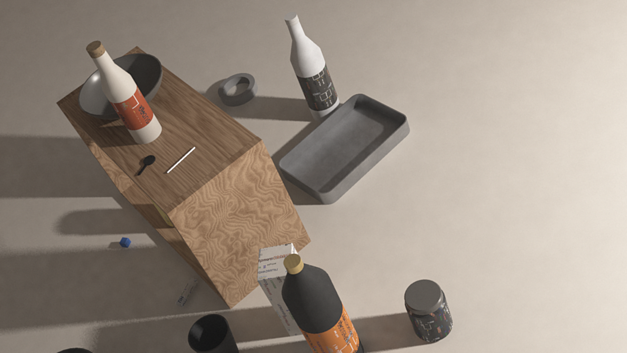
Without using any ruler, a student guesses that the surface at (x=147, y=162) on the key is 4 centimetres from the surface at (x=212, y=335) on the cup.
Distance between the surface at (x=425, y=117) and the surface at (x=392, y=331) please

57 centimetres

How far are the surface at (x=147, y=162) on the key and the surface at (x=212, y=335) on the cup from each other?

37 centimetres

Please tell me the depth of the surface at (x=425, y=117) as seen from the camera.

188 centimetres

